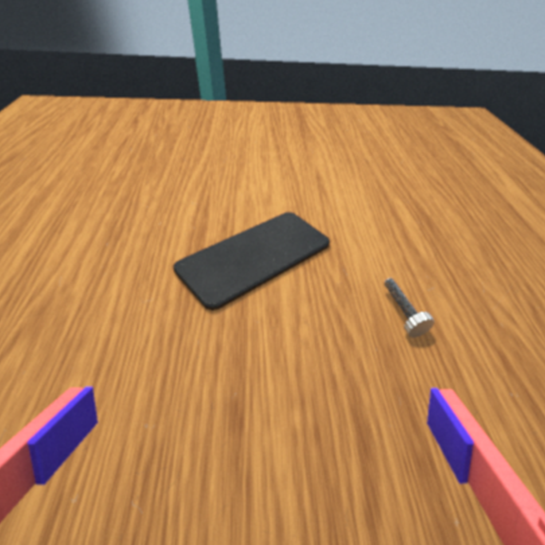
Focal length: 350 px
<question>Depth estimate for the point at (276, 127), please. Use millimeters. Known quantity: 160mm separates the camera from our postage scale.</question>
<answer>588mm</answer>
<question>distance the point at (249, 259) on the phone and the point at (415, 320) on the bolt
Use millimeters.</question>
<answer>162mm</answer>
